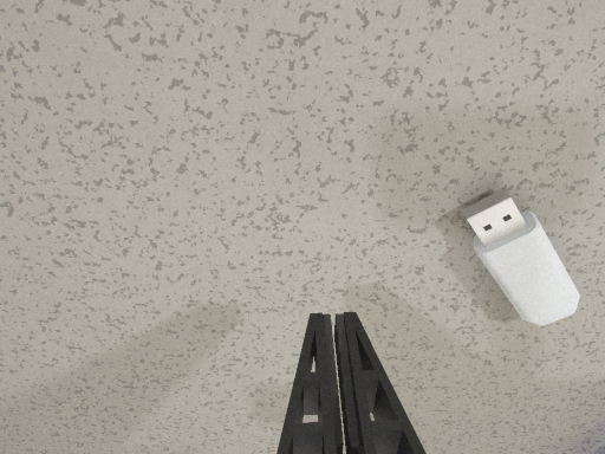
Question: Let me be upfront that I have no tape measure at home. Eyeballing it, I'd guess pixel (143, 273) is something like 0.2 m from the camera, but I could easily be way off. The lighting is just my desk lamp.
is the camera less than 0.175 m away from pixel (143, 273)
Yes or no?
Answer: Yes.

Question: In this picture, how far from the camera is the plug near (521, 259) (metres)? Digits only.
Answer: 0.135

